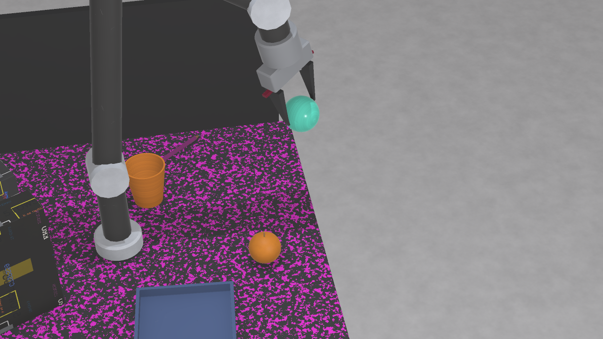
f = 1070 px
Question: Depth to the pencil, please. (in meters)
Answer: 2.23

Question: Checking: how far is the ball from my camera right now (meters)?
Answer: 1.91

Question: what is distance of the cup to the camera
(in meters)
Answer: 2.03

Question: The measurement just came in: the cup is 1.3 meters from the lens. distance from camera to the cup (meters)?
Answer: 1.3

